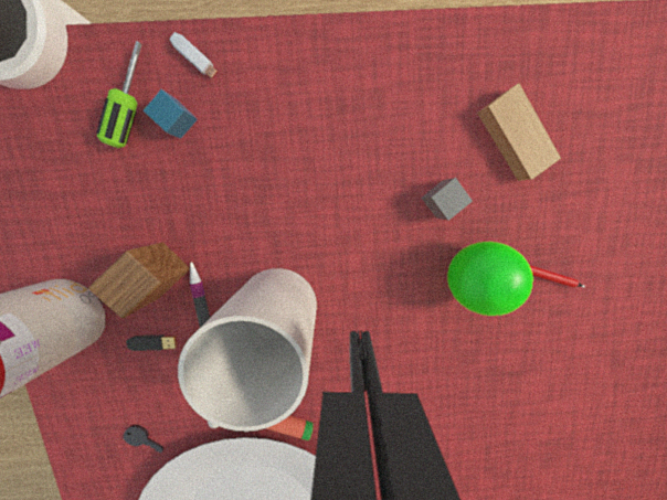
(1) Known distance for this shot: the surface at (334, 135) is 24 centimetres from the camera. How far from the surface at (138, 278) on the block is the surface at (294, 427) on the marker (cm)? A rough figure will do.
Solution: I get 21 centimetres.
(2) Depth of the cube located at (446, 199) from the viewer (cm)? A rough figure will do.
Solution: 23 centimetres.
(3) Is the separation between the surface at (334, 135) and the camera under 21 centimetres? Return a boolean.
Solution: False
